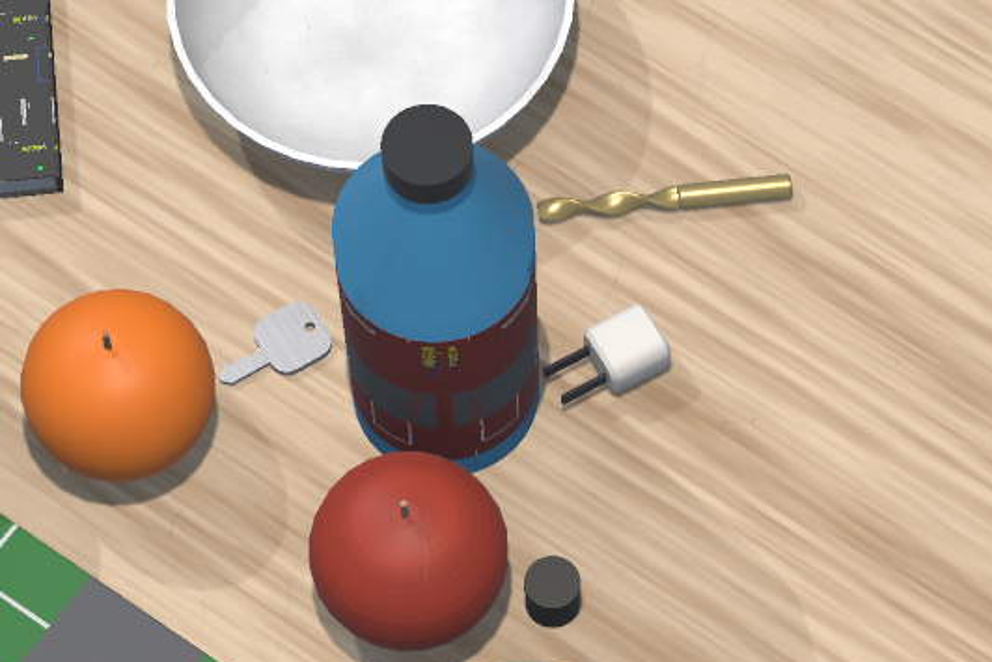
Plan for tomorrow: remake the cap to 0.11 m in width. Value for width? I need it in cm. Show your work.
Depth ≈ 140.7 cm
Endpoints: (524, 592), (578, 592)
Size in pixels = 578 − 524 = 54 px
Focal length ≈ 3970 px
Physical size = depth × size in pixels ÷ focal length = 140.7 × 54 ÷ 3970 = 1.9 cm
